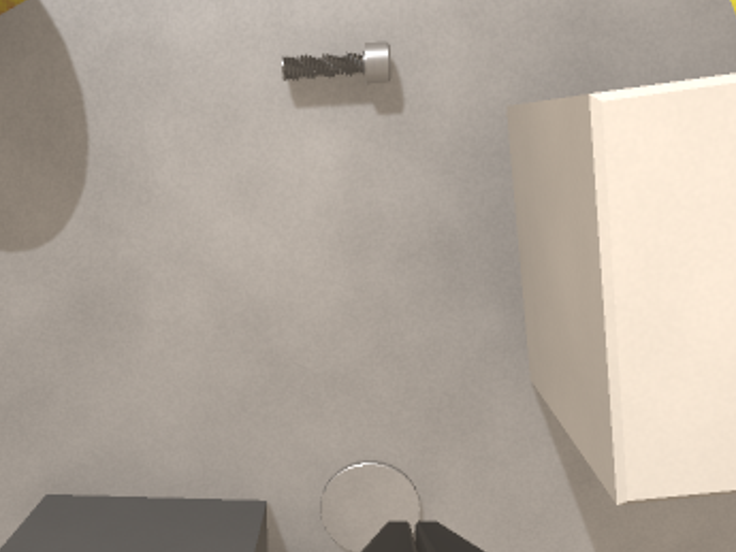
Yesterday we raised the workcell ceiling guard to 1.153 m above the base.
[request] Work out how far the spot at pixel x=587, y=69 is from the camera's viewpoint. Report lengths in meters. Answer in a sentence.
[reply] Relative to the camera, the spot at pixel x=587, y=69 sits at a depth of 0.154 m.
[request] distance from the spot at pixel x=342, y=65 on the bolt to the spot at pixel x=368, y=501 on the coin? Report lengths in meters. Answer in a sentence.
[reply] The spot at pixel x=342, y=65 on the bolt and the spot at pixel x=368, y=501 on the coin are 0.094 m apart.
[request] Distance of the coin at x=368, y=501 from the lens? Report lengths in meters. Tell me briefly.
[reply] The depth of the coin at x=368, y=501 is 0.169 m.
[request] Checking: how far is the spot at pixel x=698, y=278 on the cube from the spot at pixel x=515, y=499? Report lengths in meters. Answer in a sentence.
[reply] Taking depth into account, the spot at pixel x=698, y=278 on the cube and the spot at pixel x=515, y=499 are 0.085 m apart.
